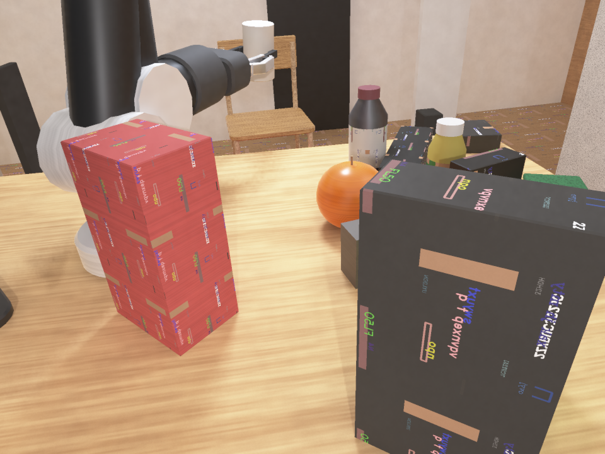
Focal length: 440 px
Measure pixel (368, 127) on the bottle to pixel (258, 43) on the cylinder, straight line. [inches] 8.5
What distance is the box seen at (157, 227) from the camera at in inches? 11.7
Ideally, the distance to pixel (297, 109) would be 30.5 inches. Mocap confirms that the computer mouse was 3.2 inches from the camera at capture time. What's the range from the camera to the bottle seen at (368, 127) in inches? 23.3
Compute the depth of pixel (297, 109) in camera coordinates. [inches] 99.8
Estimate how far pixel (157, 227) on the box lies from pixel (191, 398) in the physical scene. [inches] 4.9
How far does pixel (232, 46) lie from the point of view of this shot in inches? 92
